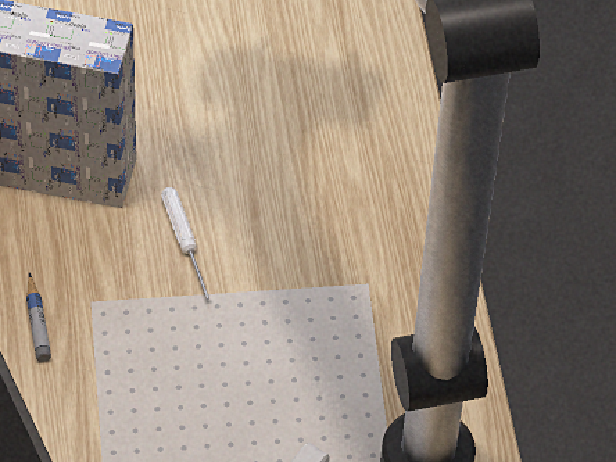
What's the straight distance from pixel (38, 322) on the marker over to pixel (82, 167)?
Approx. 0.15 m.
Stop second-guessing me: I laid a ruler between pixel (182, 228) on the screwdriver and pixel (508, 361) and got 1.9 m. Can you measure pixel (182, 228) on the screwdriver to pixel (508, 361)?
1.9 m.
